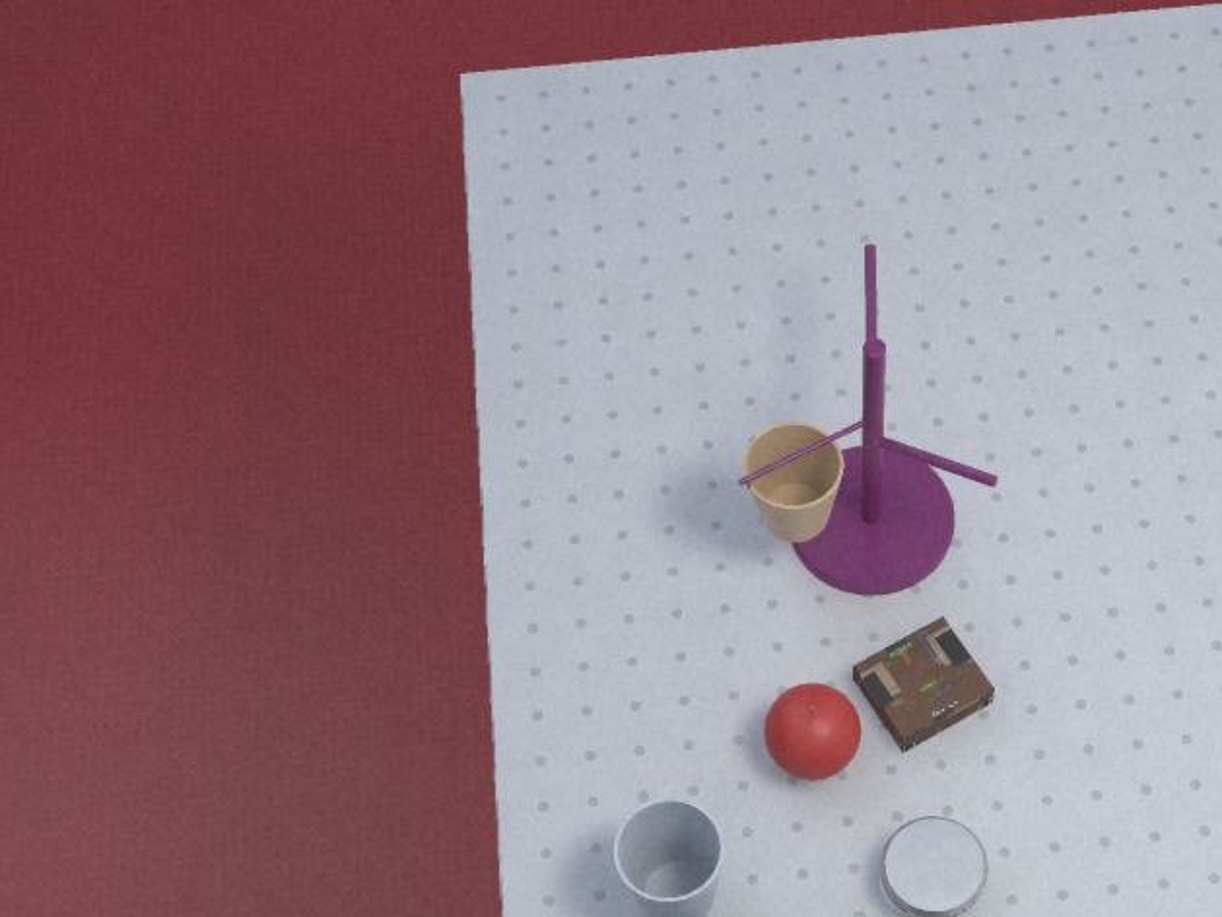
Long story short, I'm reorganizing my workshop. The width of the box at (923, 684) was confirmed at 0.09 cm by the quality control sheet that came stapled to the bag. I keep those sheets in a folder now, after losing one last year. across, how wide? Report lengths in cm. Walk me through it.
0.09 cm can't be right, so I'll go by the picture.
Depth ~ 186.8 cm
Endpoints: (875, 711), (970, 657)
Size in pixels = sqrt((970 - 875)**2 + (711 - 657)**2) = 109 px
Focal length ~ 2290 px
Physical size = depth * size in pixels / focal length = 186.8 * 109 / 2290 = 8.9 cm
